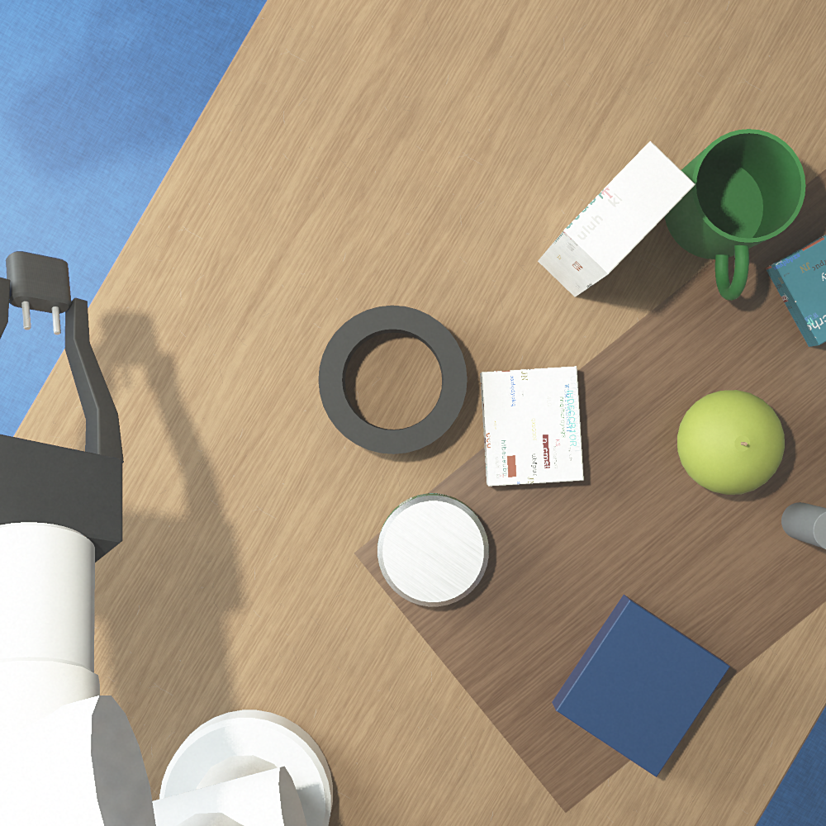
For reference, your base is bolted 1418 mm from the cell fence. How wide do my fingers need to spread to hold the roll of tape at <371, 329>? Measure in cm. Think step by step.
Distance: about 101.6 cm
Edge pixels: (340, 327), (445, 432)
Size in pixels = sqrt((445 - 340)^2 + (432 - 327)^2) = 148 px
Focal length: about 1360 px
True size = distance * size in pixels / focal length = 101.6 * 148 / 1360 = 11.1 cm
